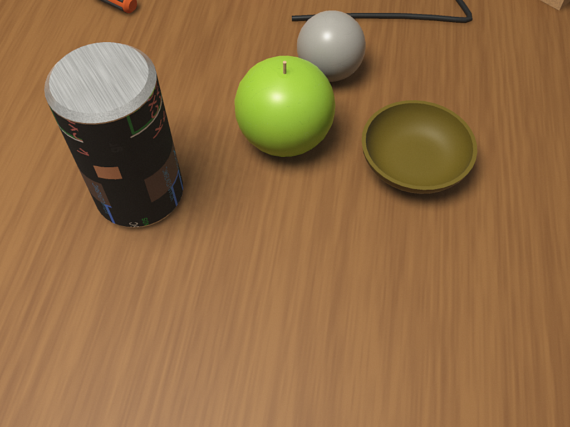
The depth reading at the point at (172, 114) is 0.513 meters.
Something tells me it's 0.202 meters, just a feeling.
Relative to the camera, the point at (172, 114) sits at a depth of 0.513 meters.
